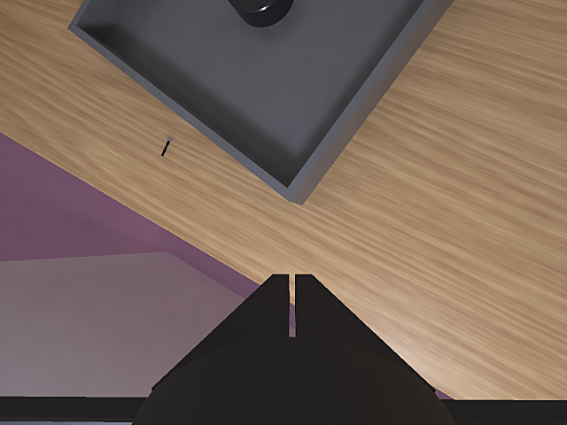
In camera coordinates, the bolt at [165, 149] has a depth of 399 mm.
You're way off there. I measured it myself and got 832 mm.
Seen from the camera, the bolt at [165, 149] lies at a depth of 832 mm.
